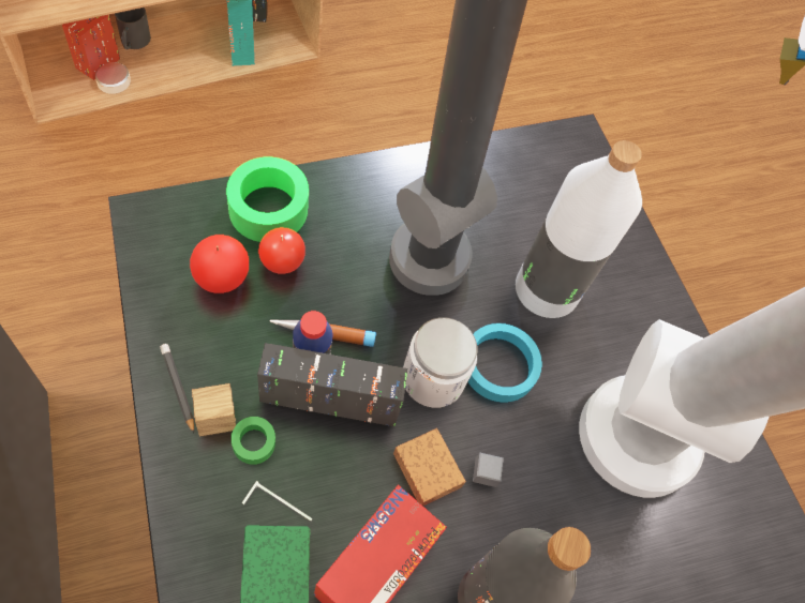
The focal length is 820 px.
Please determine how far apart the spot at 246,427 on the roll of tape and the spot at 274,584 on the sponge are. 7.1 inches
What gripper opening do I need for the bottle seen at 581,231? 3.4 inches
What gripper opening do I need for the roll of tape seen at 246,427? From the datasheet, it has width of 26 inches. Roughly 2 inches. The 26 inches figure must have the wrong number or unit.
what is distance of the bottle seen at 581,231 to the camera 36.3 inches
